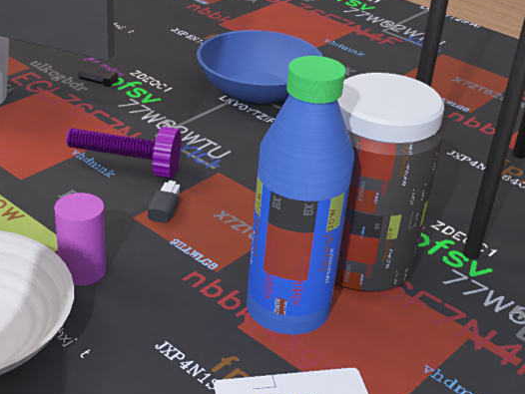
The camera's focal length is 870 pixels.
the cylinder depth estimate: 21.4 in
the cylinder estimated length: 2.3 in
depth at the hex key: 31.3 in
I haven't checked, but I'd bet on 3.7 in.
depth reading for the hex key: 31.3 in
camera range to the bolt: 26.2 in
